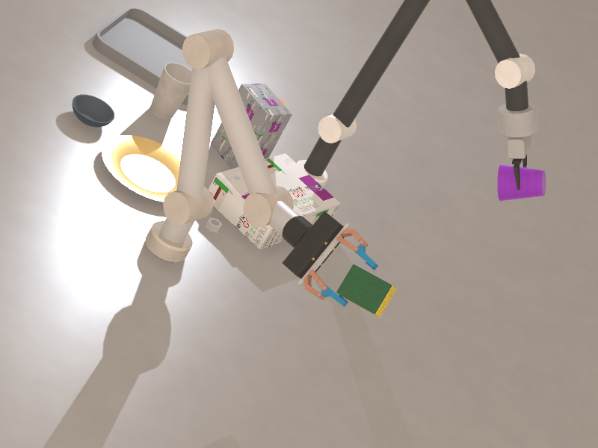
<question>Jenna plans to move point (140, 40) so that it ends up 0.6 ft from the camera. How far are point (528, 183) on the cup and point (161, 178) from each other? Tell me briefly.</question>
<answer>~2.2 ft</answer>
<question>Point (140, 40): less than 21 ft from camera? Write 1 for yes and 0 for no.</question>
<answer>1</answer>
